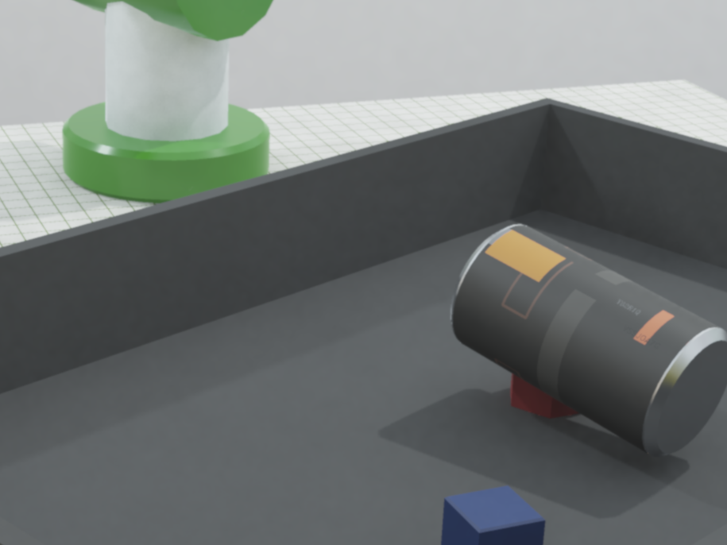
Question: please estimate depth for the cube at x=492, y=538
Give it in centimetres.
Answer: 70

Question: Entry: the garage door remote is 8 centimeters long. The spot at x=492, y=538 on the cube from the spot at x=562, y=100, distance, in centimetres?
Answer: 77.1

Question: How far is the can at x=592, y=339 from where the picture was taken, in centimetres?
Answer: 79.4

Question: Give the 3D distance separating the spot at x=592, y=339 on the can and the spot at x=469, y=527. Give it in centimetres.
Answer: 13.1

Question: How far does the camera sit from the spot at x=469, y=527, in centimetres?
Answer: 70.3

